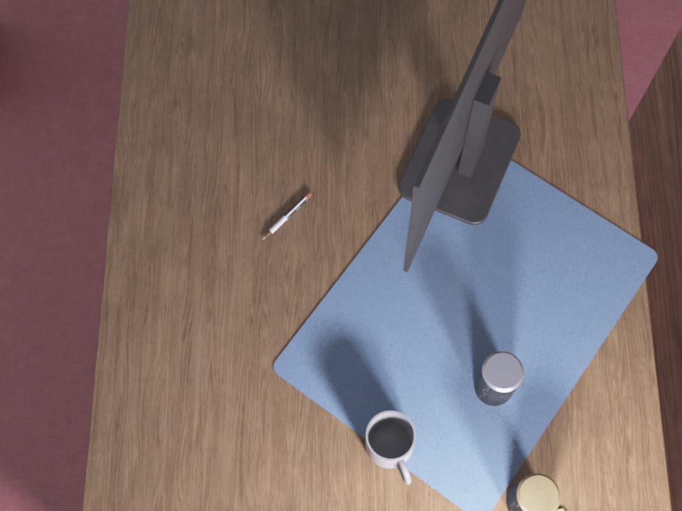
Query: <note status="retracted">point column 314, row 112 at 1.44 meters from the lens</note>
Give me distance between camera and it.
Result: Looks like 1.82 meters.
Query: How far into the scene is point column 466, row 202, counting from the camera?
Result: The depth is 1.74 meters.
